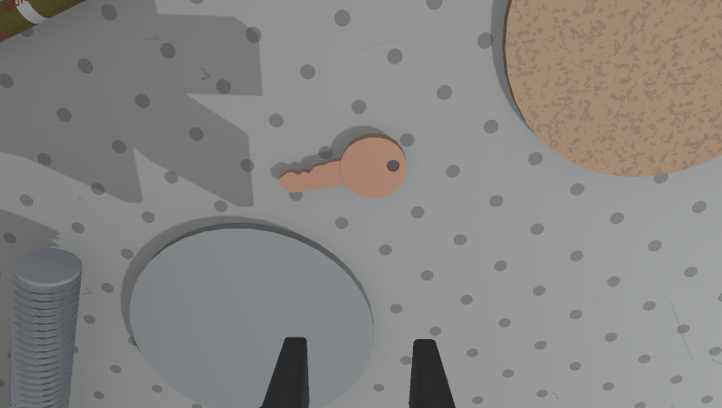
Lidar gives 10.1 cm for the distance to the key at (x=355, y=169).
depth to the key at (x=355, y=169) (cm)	10.1
